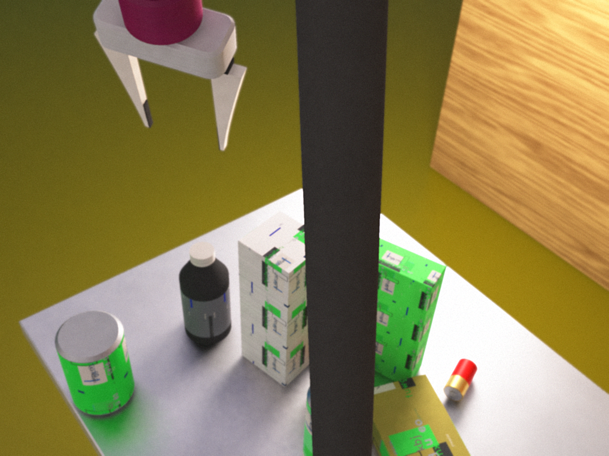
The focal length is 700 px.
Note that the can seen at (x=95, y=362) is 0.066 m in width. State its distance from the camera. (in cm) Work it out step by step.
True size ≈ 6.6 cm (your figure)
Opposite edges: (63, 370), (128, 354)
Apparent size = √((128 − 63)² + (370 − 354)²) = 67 px
Depth = focal length × true size / apparent size = 700 × 6.6 / 67 = 69.0 cm
